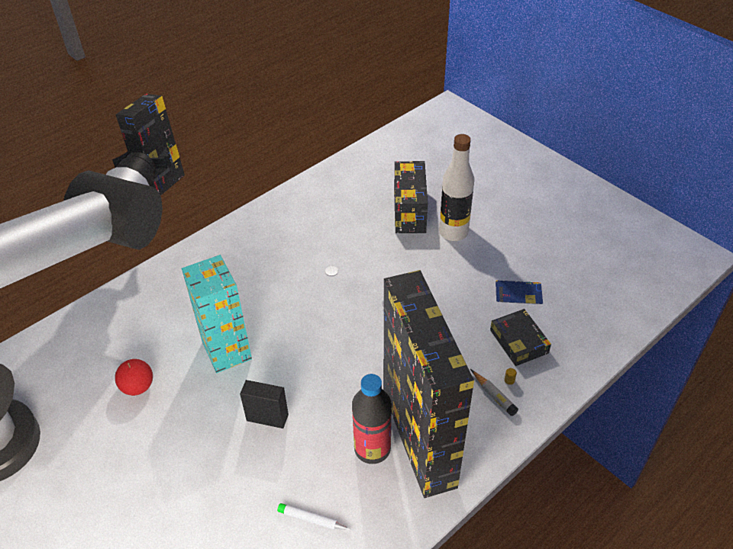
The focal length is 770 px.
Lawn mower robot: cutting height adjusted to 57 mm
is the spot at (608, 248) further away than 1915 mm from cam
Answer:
No.
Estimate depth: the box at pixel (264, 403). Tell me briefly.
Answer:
It's roughly 1210 mm from the lens.
